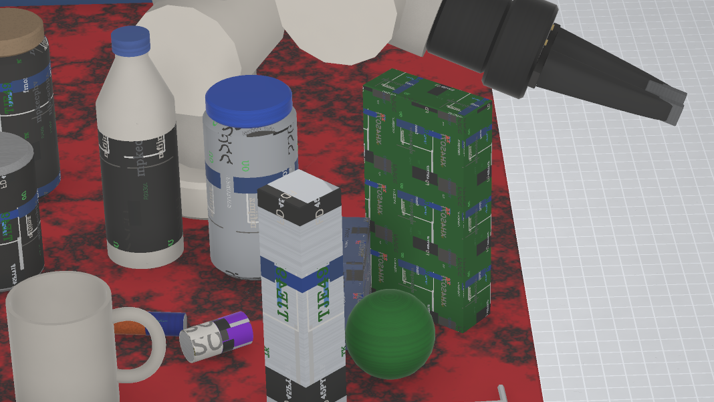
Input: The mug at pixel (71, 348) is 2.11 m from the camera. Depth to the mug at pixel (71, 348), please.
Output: That's 2.11 m.
